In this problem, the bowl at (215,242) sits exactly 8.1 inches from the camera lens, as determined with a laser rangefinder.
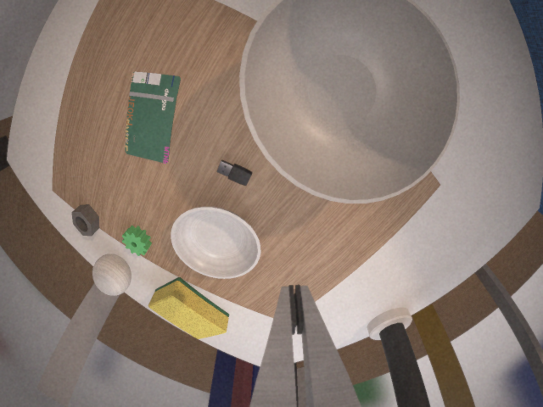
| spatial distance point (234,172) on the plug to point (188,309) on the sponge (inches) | 6.8 |
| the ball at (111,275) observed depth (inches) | 7.6 |
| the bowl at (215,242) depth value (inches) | 8.1 |
